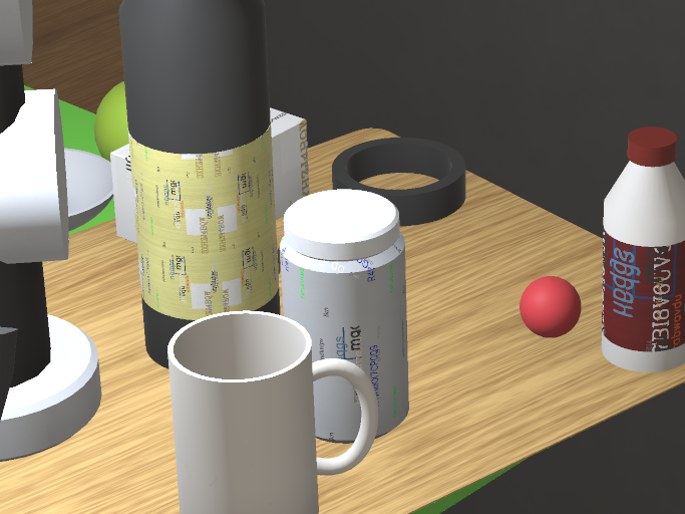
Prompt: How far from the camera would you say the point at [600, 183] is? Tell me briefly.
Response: I'd say 2.1 m.

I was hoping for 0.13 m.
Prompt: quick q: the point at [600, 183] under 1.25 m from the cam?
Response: no

